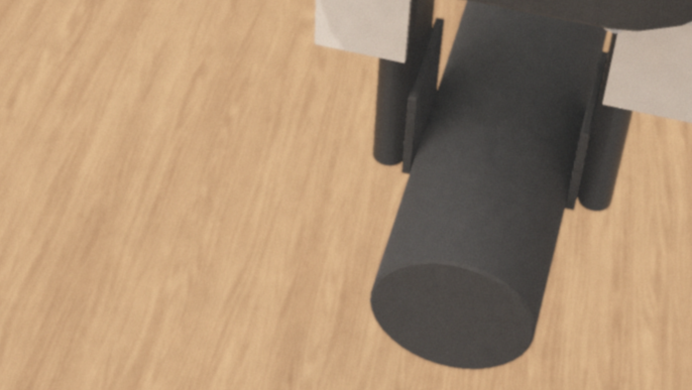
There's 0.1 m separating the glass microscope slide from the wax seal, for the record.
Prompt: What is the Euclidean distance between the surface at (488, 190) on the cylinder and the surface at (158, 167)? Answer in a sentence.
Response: That's roughly 1.93 m.

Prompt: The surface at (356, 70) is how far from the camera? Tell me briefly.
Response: 2.37 m from the camera.

